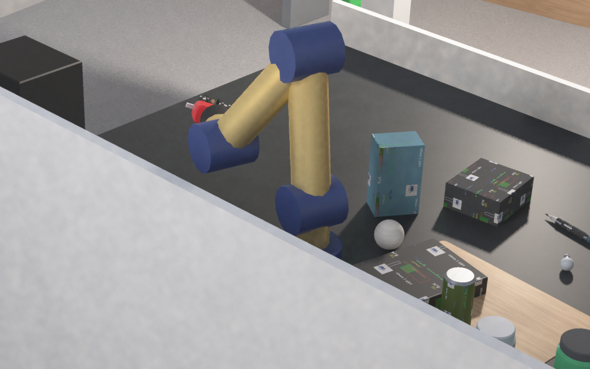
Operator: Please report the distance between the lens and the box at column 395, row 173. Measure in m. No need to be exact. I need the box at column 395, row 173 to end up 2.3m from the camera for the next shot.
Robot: 2.5m
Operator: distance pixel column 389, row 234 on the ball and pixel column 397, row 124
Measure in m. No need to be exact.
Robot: 0.6m
